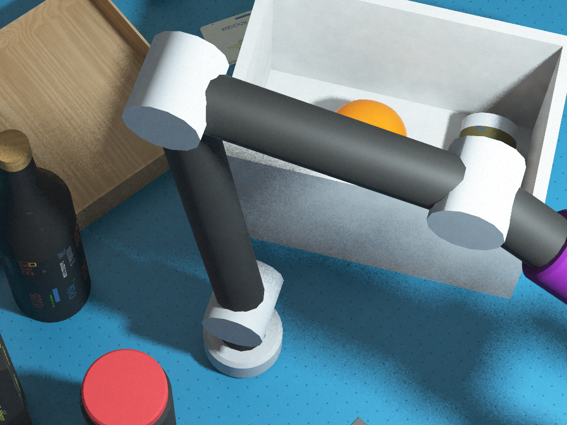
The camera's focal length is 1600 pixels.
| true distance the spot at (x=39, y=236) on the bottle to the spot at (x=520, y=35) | 48 centimetres. |
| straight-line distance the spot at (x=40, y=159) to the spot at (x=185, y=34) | 54 centimetres. |
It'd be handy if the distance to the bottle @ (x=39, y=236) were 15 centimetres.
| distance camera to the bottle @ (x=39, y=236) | 136 centimetres. |
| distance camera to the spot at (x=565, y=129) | 164 centimetres. |
